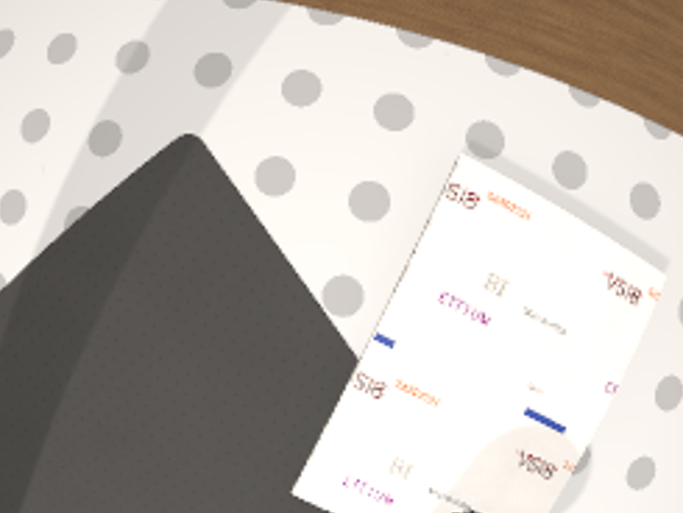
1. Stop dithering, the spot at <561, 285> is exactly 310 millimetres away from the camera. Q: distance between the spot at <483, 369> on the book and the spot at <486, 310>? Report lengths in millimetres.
about 35 millimetres
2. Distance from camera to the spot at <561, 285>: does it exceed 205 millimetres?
yes
